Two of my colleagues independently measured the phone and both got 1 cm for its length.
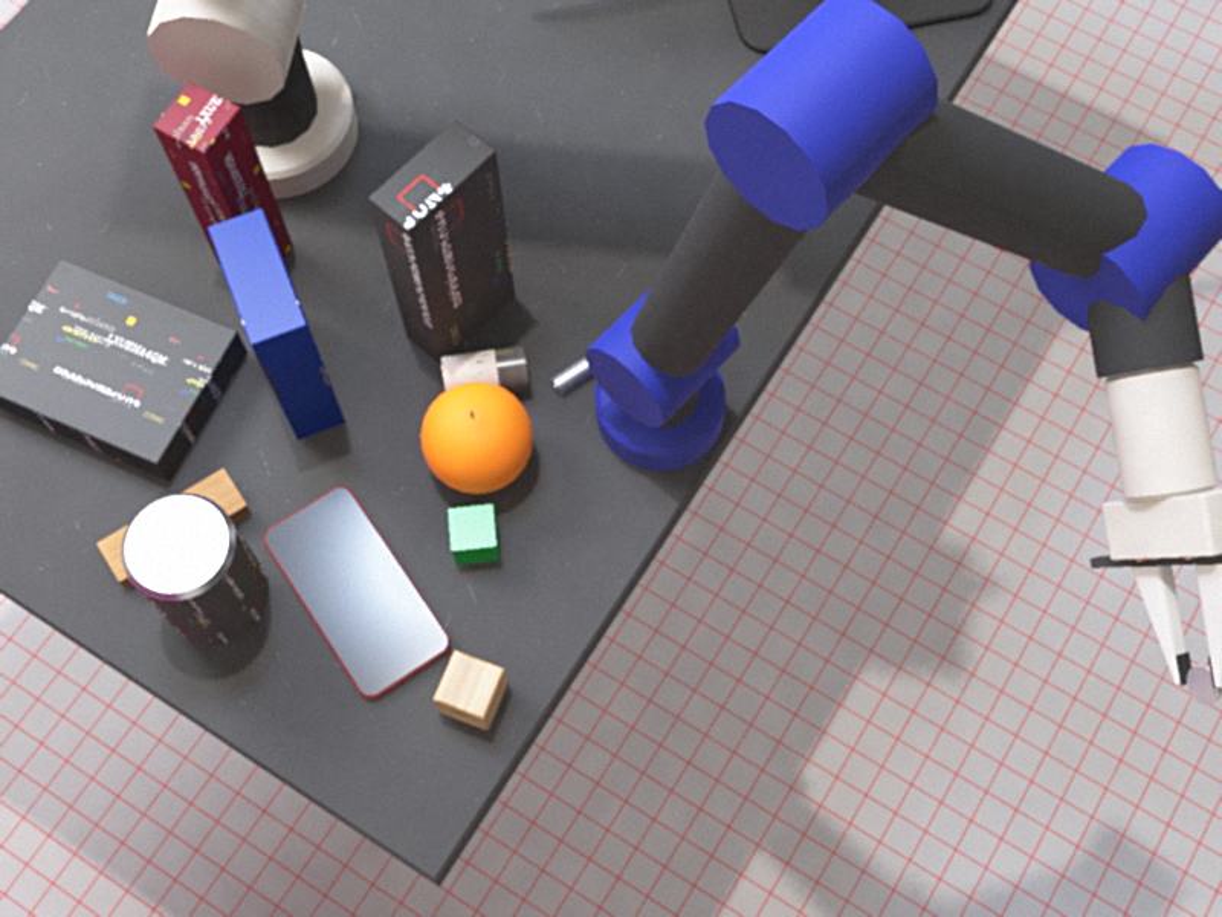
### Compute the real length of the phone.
About 14.8 cm, going by the photo. Is 1 cm a typo?

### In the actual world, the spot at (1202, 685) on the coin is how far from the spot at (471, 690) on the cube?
45.9 cm

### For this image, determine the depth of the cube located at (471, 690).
102.4 cm

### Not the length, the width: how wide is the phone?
7.1 cm

